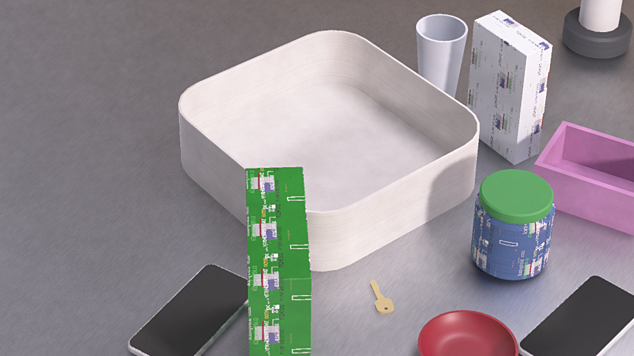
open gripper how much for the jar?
0.09 meters
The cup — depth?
1.81 meters
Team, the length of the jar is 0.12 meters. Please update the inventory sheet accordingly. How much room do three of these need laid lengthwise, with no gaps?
0.36 meters
